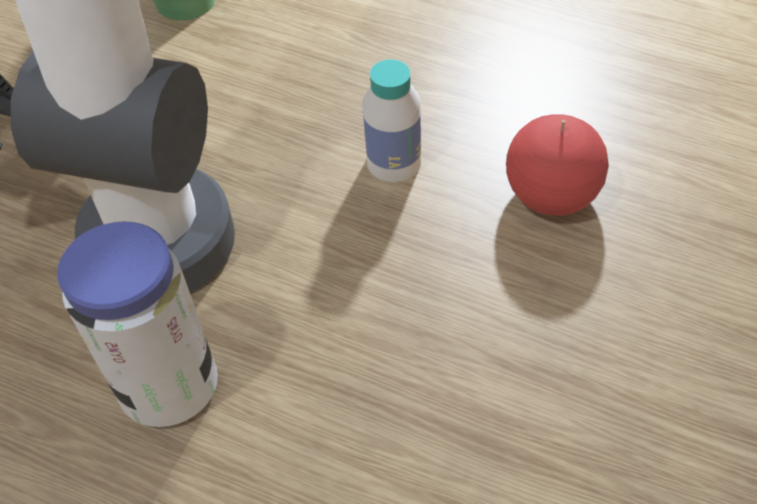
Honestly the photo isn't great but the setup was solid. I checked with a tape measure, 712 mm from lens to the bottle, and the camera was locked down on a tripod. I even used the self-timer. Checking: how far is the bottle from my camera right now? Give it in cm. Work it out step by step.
Distance from the camera = 71.2 cm (from the question)
Answer: 71.2 cm
